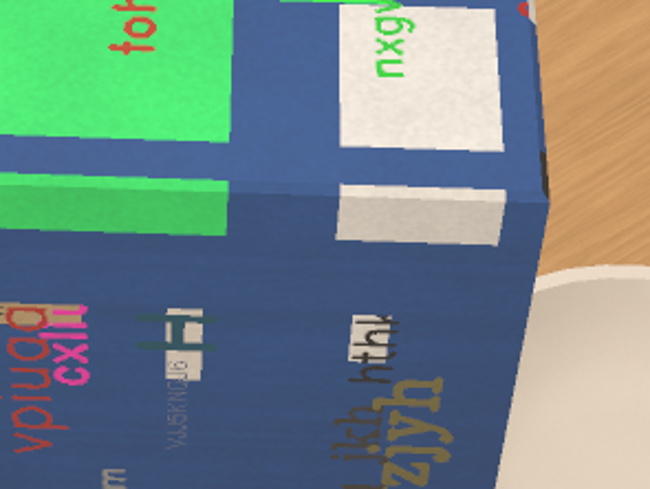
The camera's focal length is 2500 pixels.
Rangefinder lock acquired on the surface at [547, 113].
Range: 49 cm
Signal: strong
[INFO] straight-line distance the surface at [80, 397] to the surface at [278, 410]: 2.1 cm
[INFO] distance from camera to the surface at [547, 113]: 49 cm
